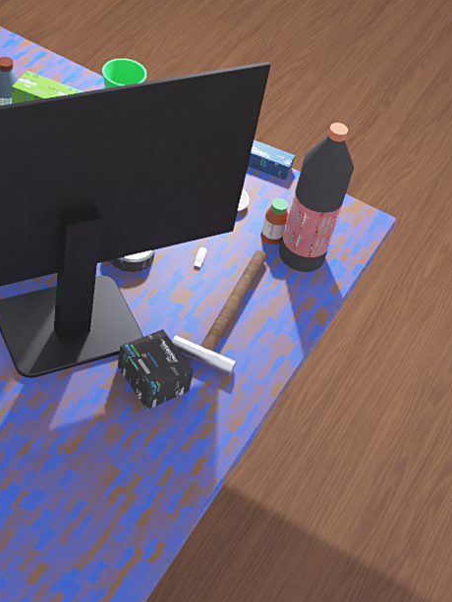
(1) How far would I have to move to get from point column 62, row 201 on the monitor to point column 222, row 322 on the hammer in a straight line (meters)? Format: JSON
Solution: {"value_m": 0.4}
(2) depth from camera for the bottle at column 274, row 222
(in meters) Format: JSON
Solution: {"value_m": 1.99}
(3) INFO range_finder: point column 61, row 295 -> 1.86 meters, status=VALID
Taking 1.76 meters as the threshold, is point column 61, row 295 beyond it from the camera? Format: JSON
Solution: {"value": true}
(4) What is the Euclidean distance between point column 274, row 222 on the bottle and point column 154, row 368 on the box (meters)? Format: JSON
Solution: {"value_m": 0.45}
